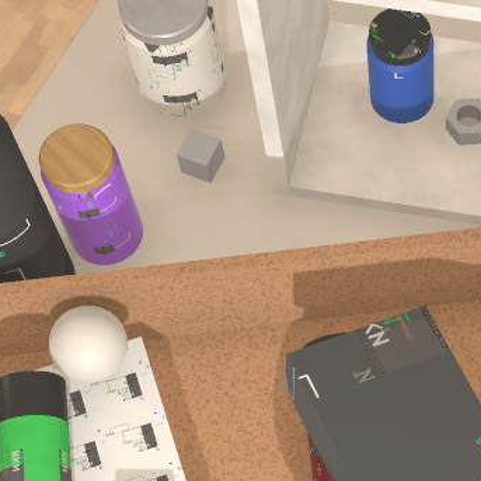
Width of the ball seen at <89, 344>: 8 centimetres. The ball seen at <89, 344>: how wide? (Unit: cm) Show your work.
True size = 8.0 cm (given)
So the width is 8.0 cm.
